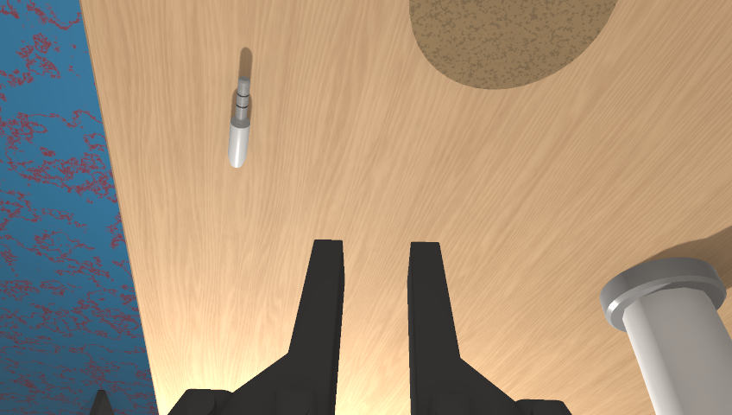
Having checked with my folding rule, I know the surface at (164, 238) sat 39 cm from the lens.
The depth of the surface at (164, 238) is 39 cm.
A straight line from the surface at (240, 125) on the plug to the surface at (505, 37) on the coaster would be 16 cm long.
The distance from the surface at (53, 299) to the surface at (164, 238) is 181 cm.
